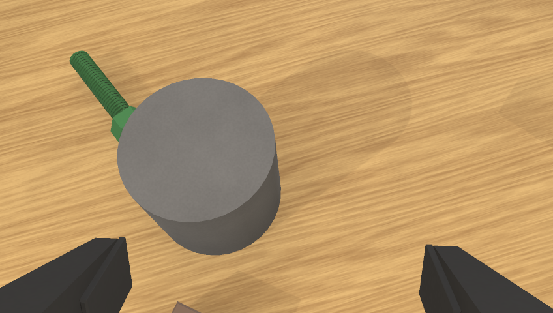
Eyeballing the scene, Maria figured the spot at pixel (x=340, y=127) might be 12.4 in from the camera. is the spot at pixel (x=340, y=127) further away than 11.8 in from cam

Nope.

